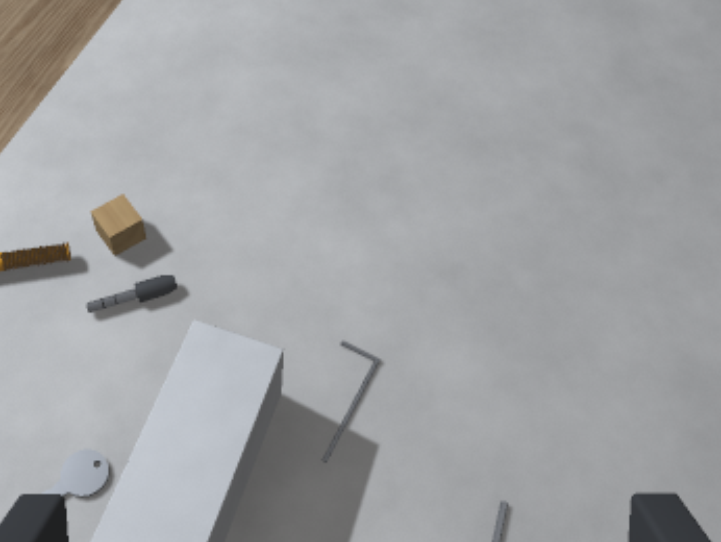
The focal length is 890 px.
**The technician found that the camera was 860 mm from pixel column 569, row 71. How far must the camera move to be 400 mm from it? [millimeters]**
460 mm

